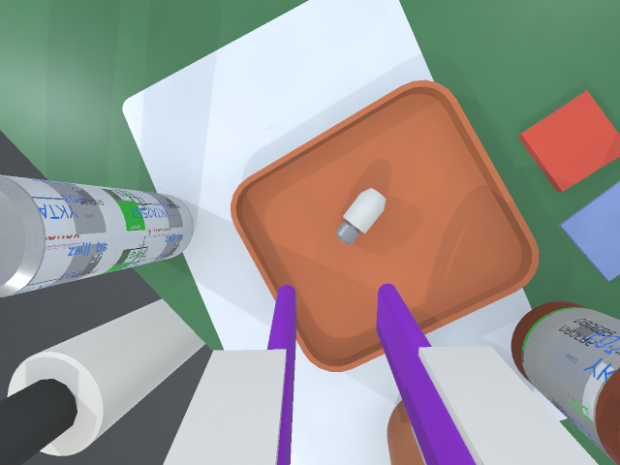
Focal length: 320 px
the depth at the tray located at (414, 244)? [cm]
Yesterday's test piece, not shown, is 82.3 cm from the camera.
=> 23.6 cm
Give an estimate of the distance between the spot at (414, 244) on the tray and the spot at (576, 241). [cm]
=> 10.9 cm
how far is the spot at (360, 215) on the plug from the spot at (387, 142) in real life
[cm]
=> 6 cm
